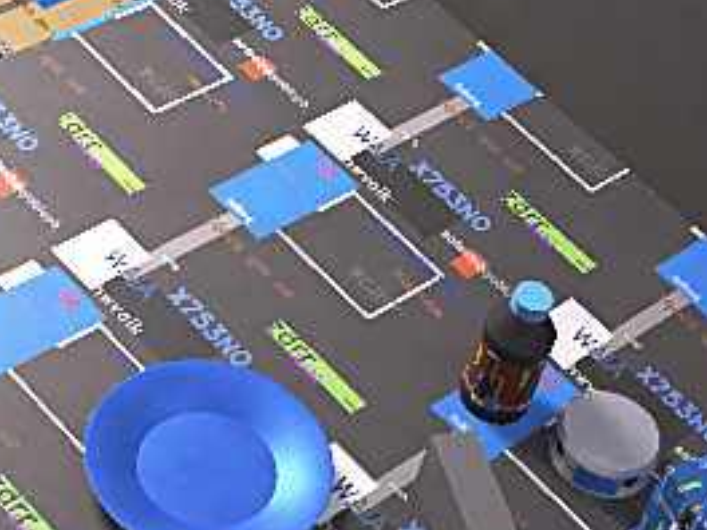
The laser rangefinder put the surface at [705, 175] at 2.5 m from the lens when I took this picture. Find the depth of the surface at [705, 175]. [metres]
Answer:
2.5 m
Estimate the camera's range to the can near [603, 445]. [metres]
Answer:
About 2.11 m
